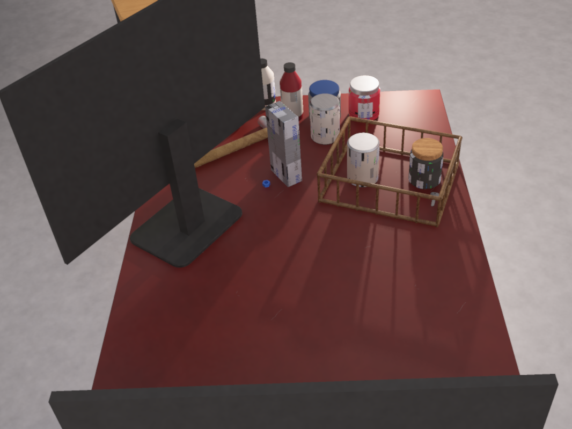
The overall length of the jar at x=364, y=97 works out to 0.11 metres.
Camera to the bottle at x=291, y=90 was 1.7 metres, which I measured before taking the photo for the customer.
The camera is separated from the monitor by 1.26 metres.
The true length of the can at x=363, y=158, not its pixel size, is 0.1 metres.
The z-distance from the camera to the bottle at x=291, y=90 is 1.7 metres.
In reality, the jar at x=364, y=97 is 0.07 metres wide.
